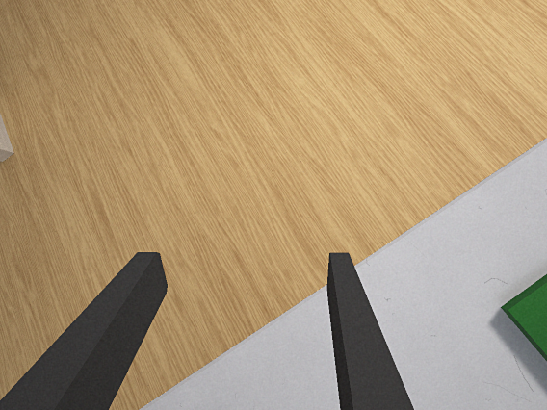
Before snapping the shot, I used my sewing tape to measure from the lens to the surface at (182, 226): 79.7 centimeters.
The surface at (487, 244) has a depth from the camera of 13 centimeters.
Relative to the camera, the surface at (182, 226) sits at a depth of 79.7 centimeters.
